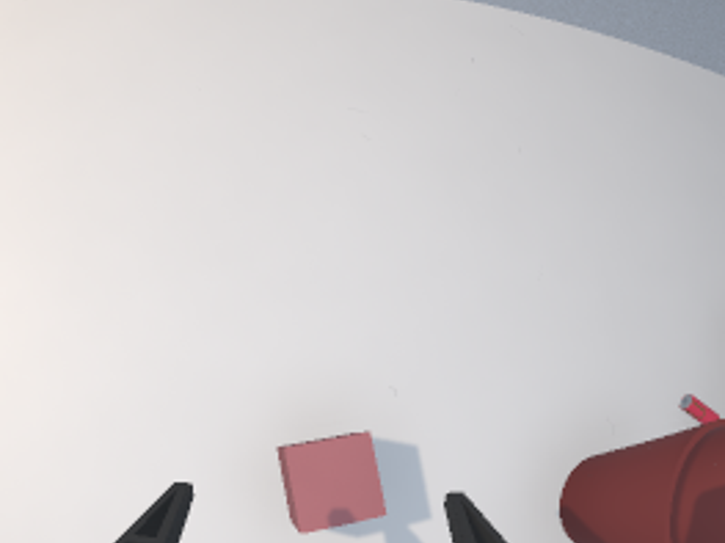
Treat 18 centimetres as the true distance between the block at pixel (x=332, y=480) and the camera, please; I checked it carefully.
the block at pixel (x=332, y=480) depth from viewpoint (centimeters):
18
